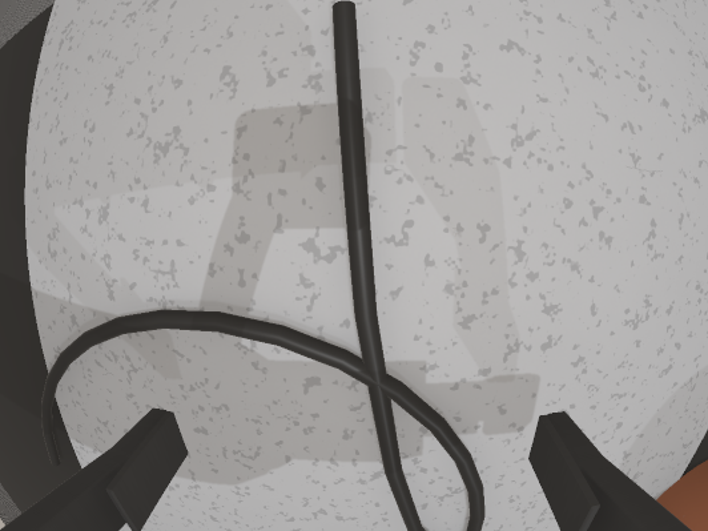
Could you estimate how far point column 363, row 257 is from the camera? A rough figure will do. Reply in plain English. Estimated at 4 in.
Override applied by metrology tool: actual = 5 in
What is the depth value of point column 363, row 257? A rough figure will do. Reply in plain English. That's 5 in.
